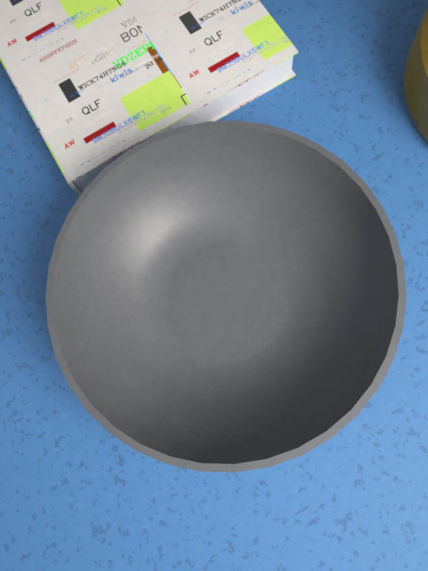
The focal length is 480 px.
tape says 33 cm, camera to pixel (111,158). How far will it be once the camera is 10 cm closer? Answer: 23 cm
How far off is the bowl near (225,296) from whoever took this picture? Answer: 32 cm
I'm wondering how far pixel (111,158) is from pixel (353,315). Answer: 19 cm
